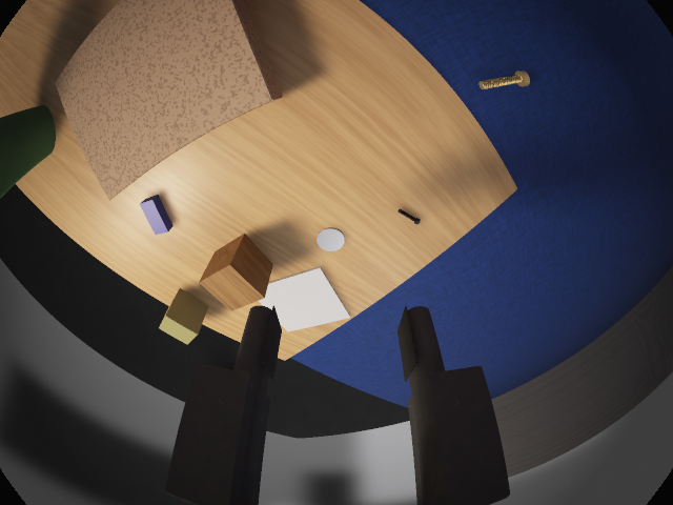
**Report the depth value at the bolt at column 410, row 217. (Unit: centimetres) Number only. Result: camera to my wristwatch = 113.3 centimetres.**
17.7

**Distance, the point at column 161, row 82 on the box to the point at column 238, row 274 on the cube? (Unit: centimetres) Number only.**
13.5

